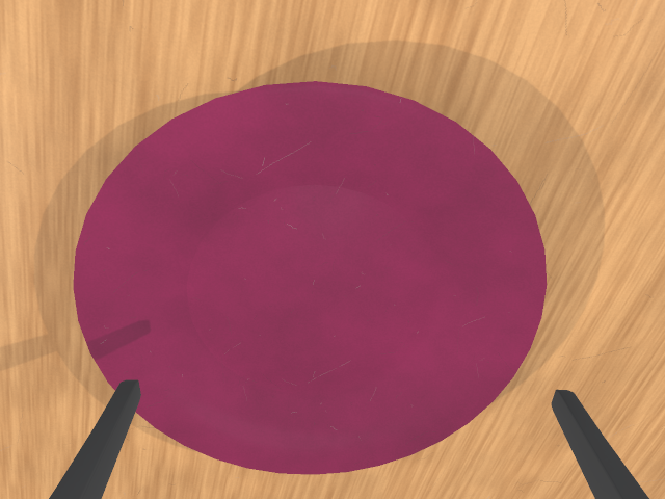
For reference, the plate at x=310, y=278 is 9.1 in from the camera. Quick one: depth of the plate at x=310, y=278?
9.1 in

